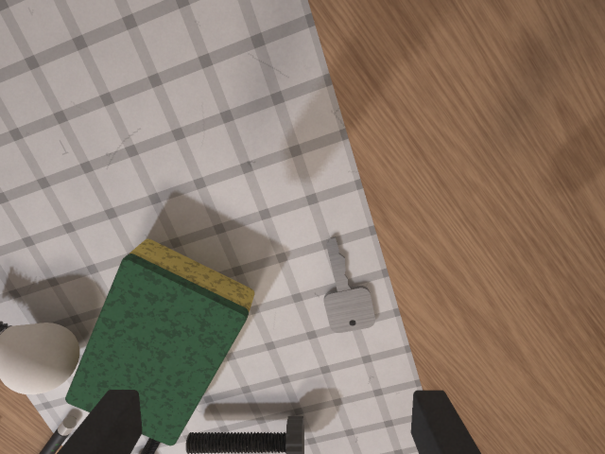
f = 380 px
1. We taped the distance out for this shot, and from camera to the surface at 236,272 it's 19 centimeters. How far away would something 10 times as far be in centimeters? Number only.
190
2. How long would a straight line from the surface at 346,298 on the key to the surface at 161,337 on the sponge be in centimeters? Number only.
9
